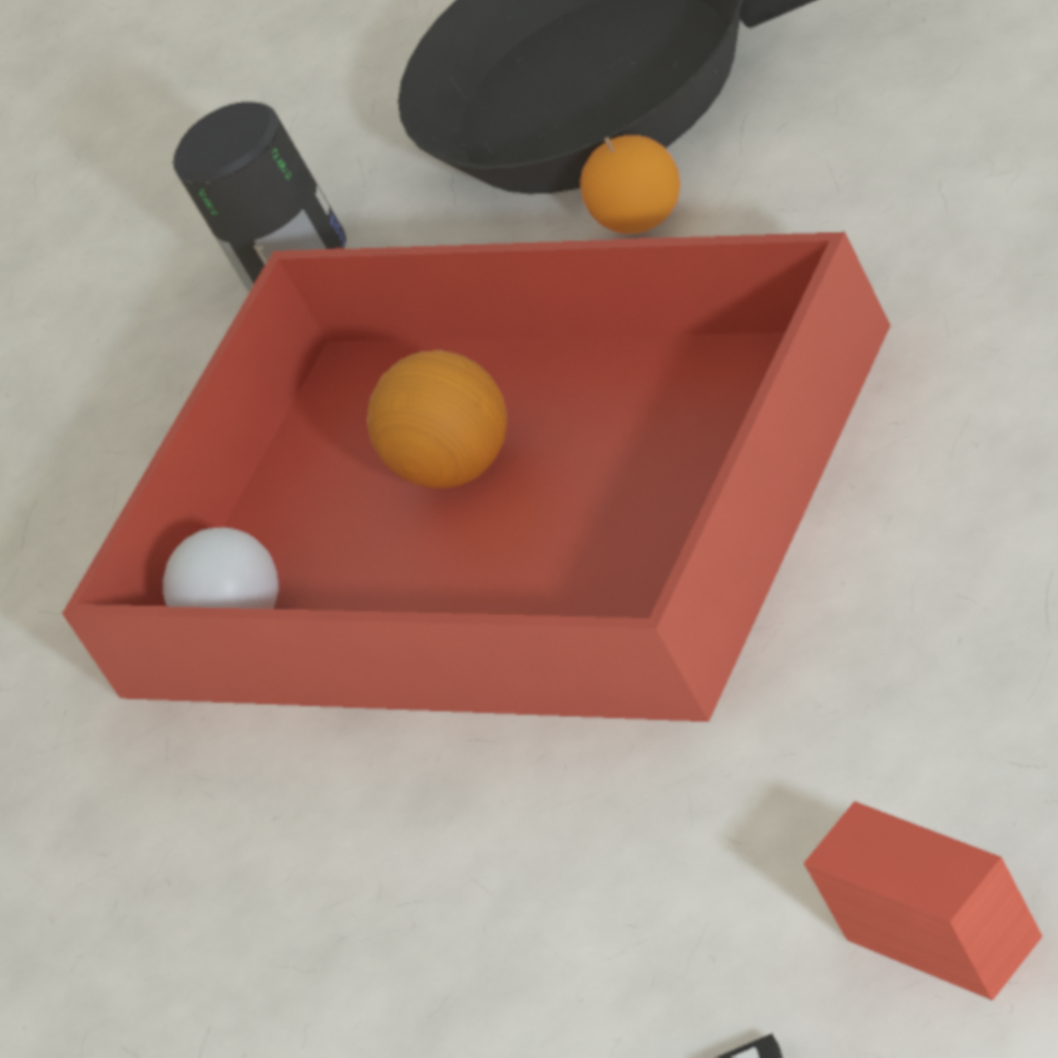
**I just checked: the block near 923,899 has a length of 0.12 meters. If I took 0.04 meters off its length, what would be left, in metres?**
0.08 meters

